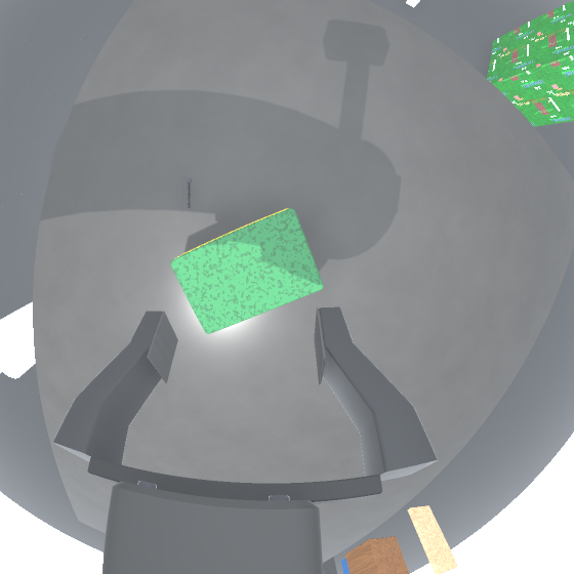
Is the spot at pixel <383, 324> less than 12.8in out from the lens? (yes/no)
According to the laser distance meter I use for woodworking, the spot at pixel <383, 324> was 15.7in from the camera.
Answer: No
